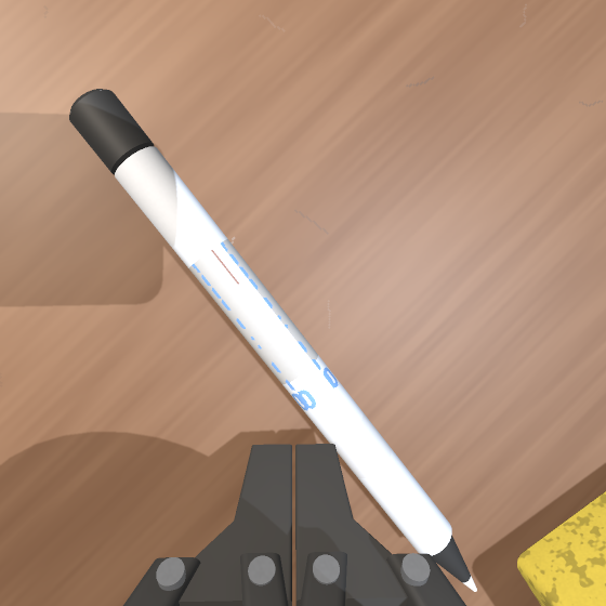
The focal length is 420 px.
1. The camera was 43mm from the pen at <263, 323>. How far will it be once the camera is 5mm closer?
38mm
